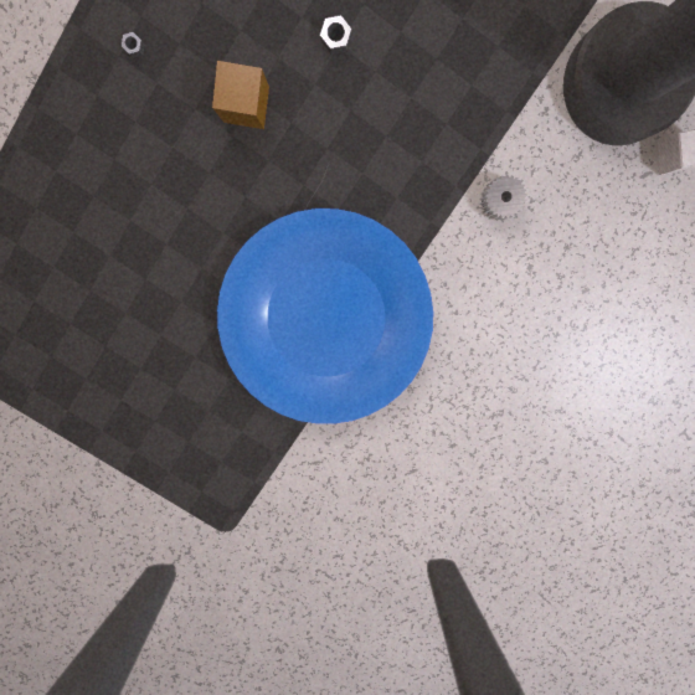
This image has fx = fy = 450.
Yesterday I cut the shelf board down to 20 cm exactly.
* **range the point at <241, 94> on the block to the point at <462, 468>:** 33.3 cm
